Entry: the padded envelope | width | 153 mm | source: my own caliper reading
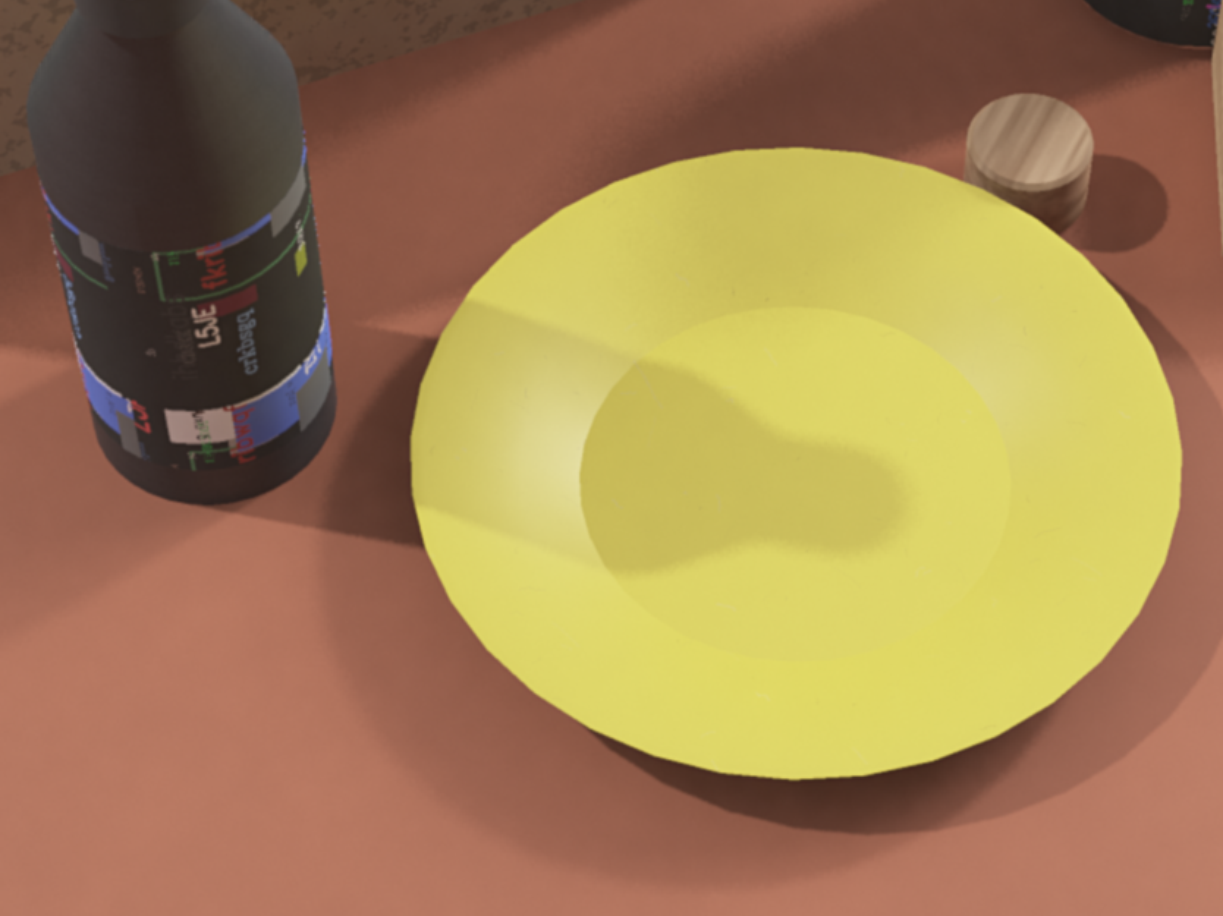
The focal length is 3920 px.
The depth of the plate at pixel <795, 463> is 955 mm.
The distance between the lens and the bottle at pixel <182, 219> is 860 mm.
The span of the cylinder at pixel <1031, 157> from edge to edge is 33 mm.
